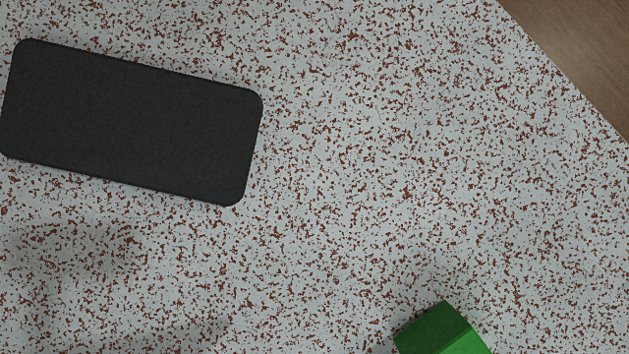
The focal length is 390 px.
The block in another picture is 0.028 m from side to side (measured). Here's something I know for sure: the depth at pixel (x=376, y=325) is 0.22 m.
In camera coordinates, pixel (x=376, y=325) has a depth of 0.22 m.
